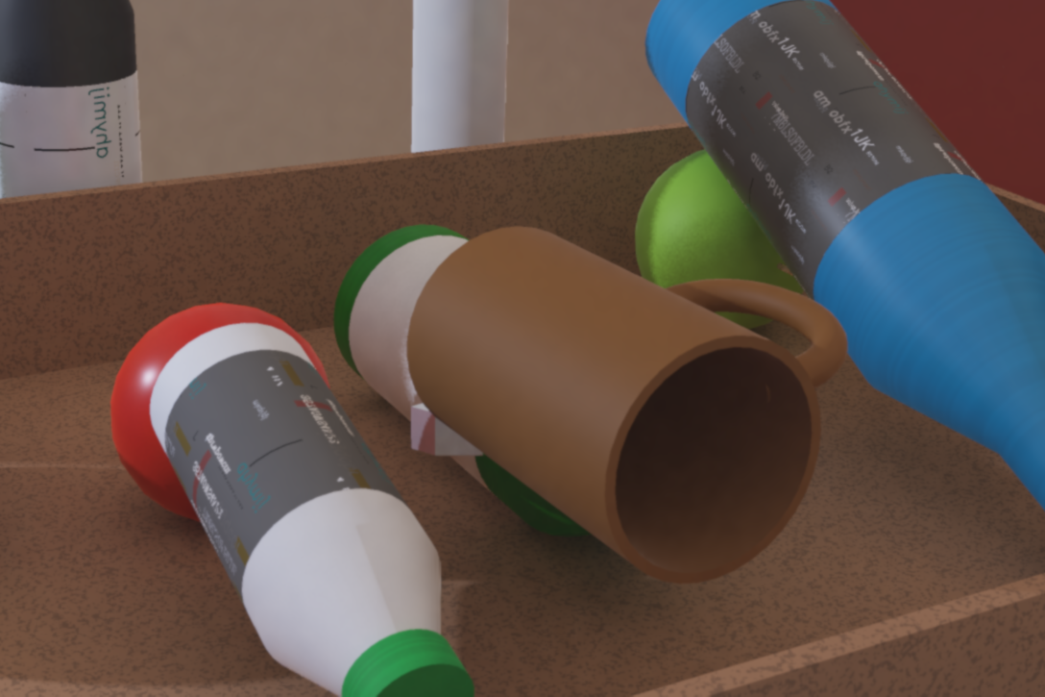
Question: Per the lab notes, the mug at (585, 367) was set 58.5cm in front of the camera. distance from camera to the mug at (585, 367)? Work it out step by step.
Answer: Distance: about 58.5 cm (as stated)
Answer: 58.5 cm
